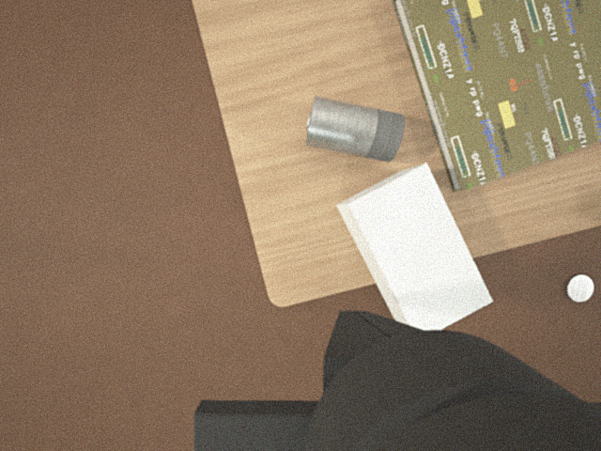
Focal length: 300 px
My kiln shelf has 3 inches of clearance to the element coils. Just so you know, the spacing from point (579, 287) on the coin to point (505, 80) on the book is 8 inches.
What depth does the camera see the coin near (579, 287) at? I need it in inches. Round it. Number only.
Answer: 11
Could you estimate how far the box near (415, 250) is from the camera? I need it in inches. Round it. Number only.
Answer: 9
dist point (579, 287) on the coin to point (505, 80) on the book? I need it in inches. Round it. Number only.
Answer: 8
